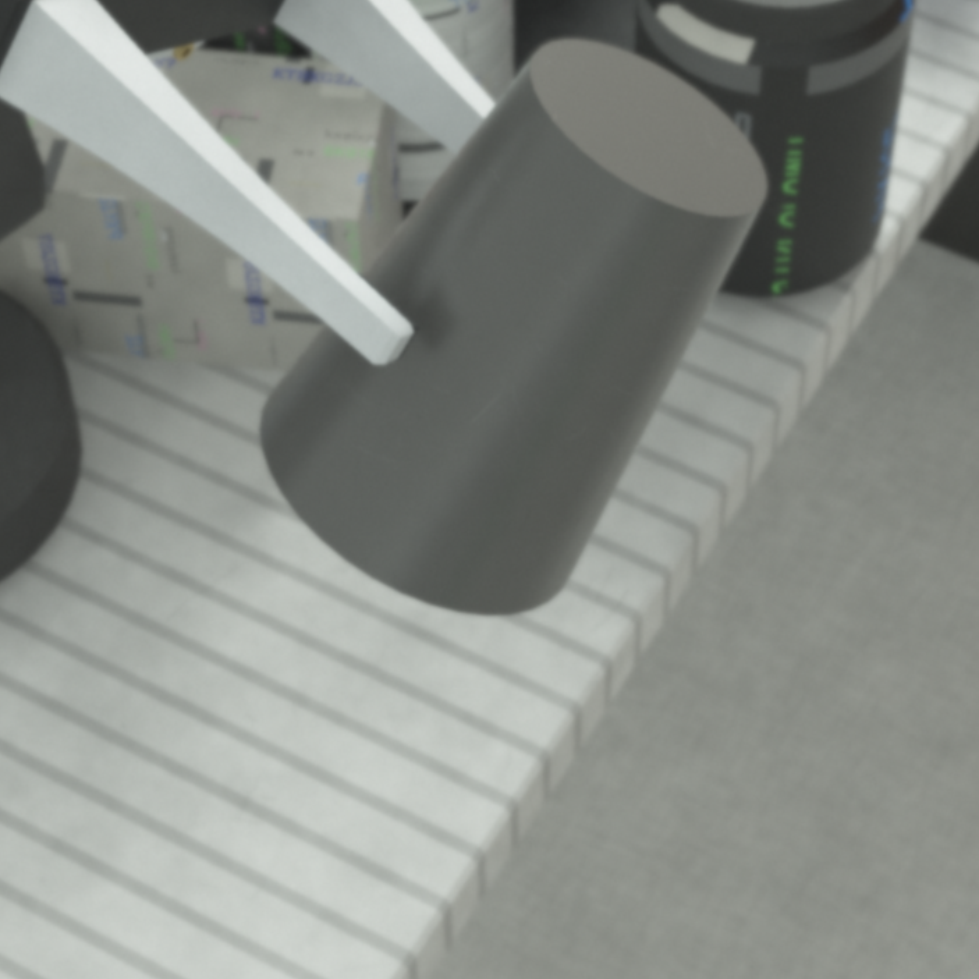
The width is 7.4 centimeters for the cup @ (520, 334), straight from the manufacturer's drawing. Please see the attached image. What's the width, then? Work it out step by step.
Real size = 7.4 cm (as stated)
No estimate is needed, so the answer is 7.4 cm.
